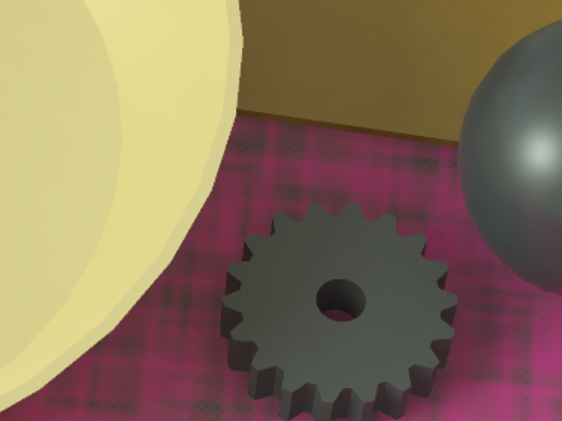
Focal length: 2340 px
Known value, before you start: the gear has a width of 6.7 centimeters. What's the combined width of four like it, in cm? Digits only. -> 26.8
